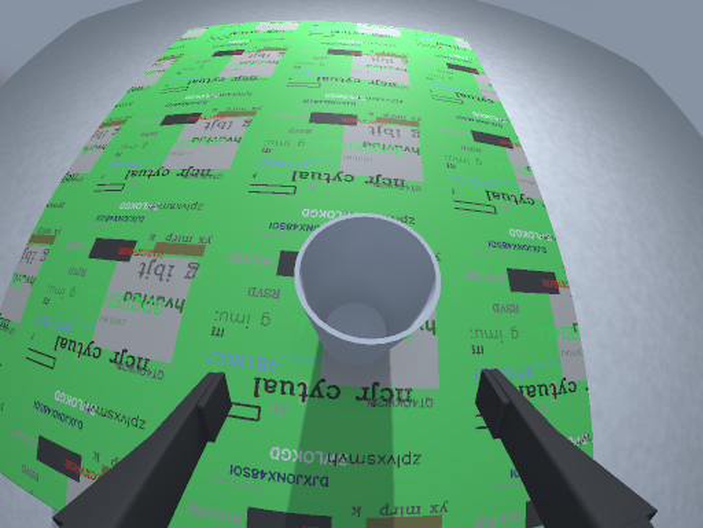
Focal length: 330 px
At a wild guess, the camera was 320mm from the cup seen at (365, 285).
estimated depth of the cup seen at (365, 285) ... 277mm
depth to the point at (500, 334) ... 297mm
